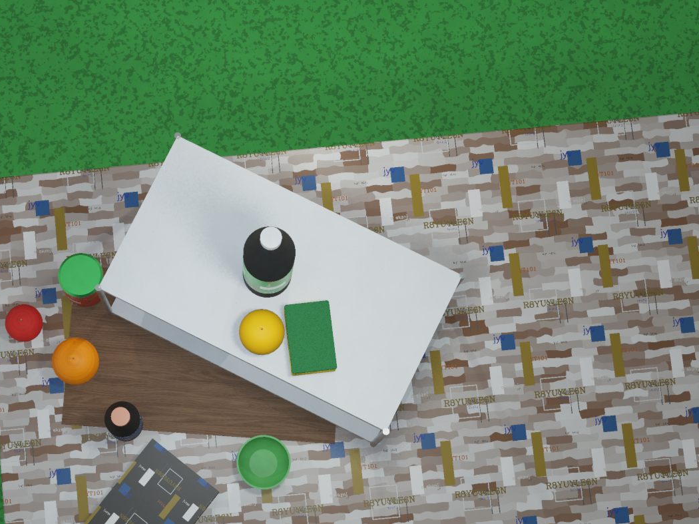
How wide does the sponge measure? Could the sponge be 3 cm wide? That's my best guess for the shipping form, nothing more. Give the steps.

Distance: about 273.3 cm
Endpoints: (287, 340), (332, 335)
Size in the image = sqrt((332 - 287)^2 + (340 - 335)^2) = 45 px
Focal length: about 1800 px
Actual size = distance * size in the image / focal length = 273.3 * 45 / 1800 = 6.8 cm
